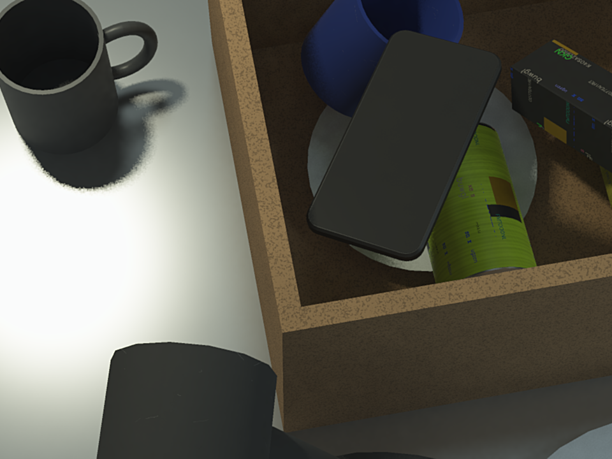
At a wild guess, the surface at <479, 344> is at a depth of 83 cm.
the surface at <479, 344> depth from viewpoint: 92.3 cm
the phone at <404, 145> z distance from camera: 92.4 cm
